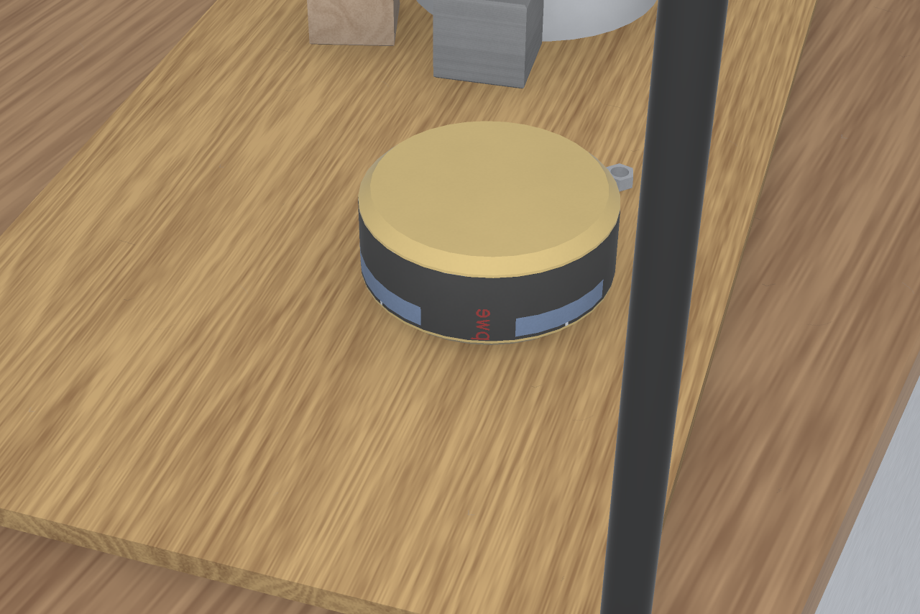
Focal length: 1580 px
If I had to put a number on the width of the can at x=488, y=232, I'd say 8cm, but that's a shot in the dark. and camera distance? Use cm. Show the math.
Actual size ≈ 8.2 cm
Opposite edges: (359, 232), (617, 232)
Apparent size = 617 − 359 = 258 px
Distance from the camera = focal length × actual size / apparent size = 1580 × 8.2 / 258 = 50.2 cm
